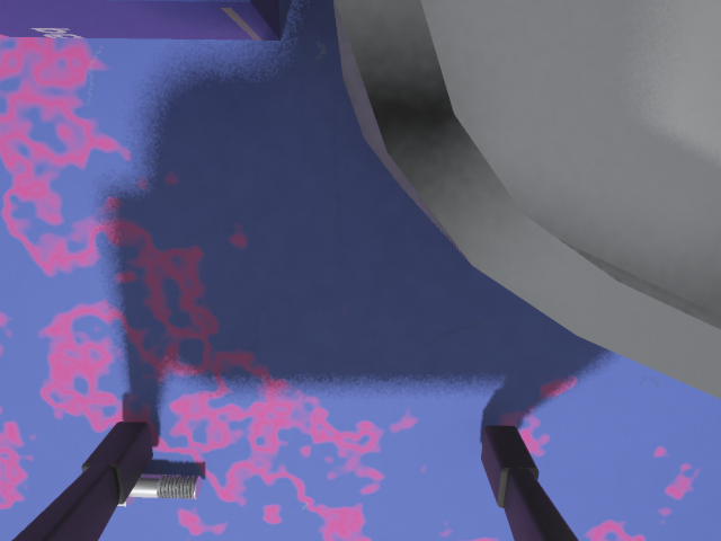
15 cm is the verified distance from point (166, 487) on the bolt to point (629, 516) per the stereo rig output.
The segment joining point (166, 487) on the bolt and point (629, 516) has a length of 15 cm.
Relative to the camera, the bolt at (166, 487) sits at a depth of 14 cm.
